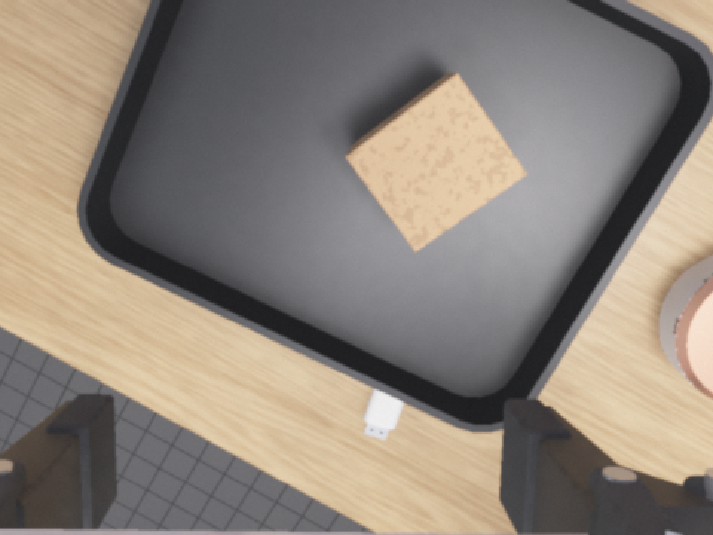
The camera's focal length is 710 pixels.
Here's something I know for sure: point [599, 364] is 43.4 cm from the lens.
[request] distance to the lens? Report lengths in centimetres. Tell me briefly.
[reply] Depth: 43.4 cm.
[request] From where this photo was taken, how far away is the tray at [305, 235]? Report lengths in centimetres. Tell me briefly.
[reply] The depth is 41.6 cm.
